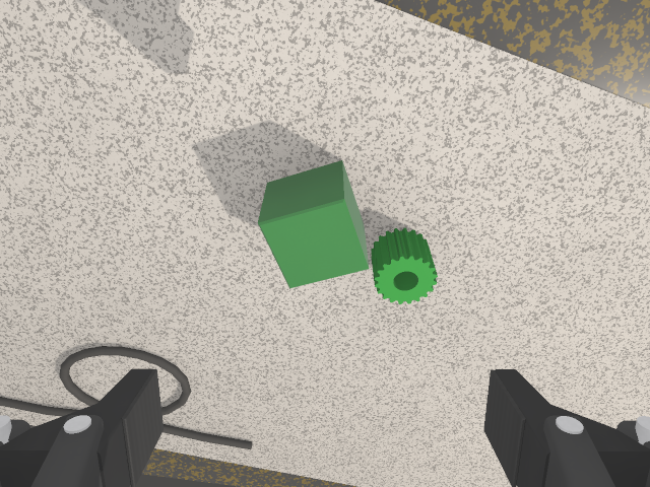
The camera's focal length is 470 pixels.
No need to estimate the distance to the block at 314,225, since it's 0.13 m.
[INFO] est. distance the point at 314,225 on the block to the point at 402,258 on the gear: 0.034 m.
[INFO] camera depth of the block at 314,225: 0.13 m.
